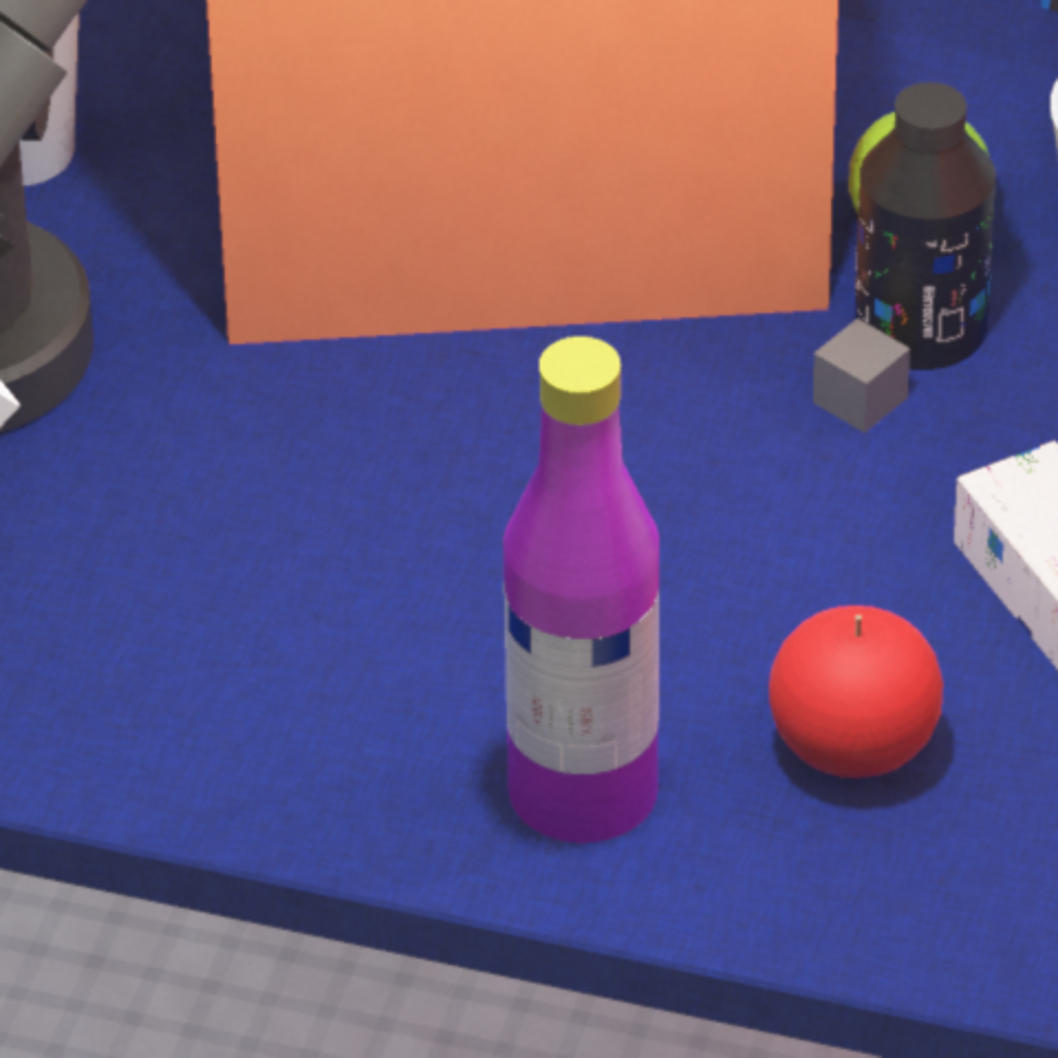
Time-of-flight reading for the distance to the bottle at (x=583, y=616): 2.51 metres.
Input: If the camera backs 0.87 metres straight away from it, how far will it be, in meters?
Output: 3.38 metres
